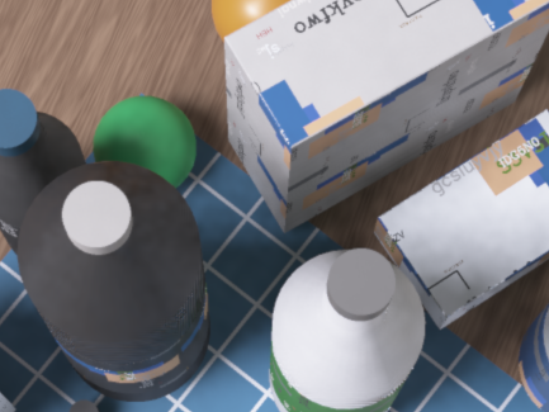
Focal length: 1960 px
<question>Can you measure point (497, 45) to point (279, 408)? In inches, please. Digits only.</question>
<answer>10.3</answer>
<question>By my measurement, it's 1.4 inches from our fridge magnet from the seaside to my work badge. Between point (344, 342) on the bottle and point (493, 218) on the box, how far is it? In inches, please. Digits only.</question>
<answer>9.4</answer>
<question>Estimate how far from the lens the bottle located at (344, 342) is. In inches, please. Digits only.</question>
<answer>36.6</answer>
